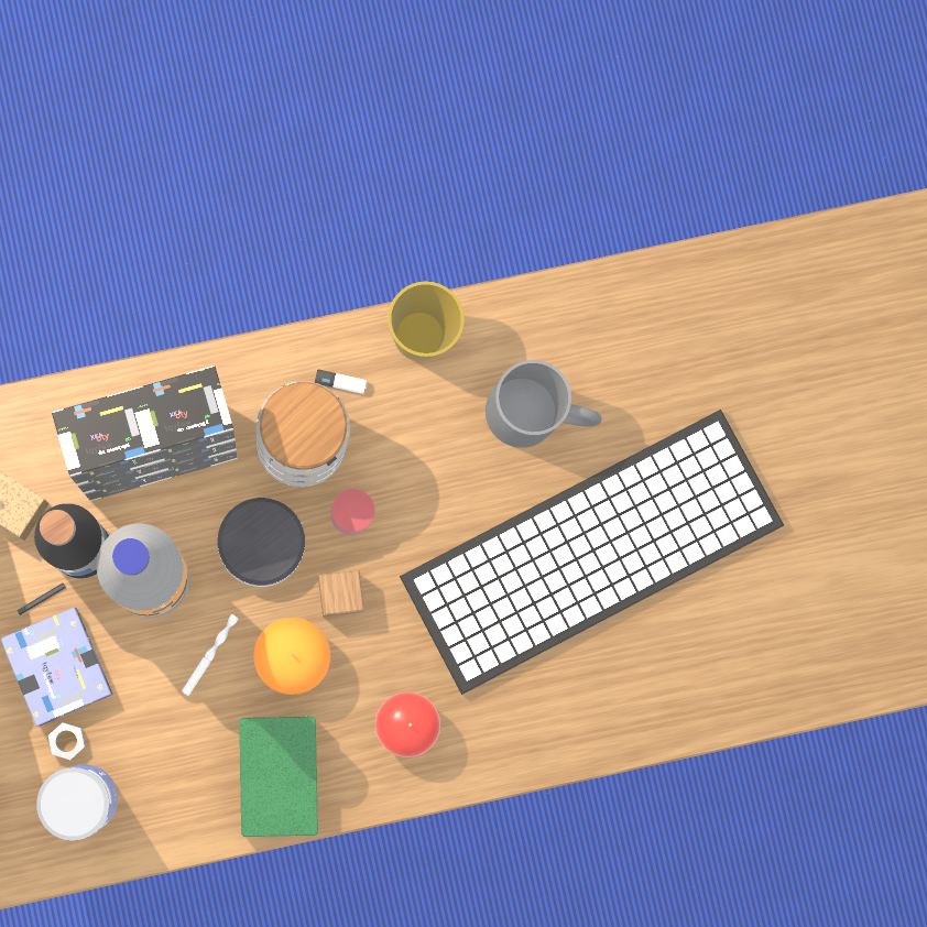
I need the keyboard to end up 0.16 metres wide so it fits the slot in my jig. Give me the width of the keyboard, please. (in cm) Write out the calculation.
Distance from the camera ≈ 200.1 cm
Edge pixels: (561, 492), (623, 610)
Size in the image = √((623 - 561)² + (610 - 492)²) = 133 px
Focal length ≈ 2050 px
Actual size = distance from the camera · size in the image / focal length = 200.1 · 133 / 2050 = 13.0 cm
